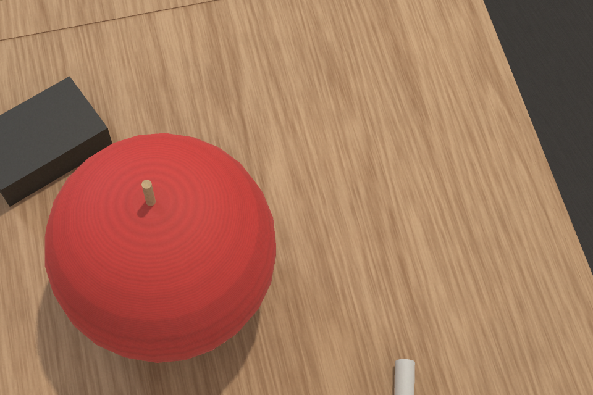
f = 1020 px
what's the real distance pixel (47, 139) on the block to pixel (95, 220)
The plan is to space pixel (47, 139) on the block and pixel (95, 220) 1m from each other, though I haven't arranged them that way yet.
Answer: Measured point to point, pixel (47, 139) on the block and pixel (95, 220) are 0.072m apart.
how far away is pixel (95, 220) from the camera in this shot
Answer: Relative to the camera, pixel (95, 220) sits at a depth of 0.266m.
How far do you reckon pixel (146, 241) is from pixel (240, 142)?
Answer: The vector from pixel (146, 241) to pixel (240, 142) has a length of 0.088m.
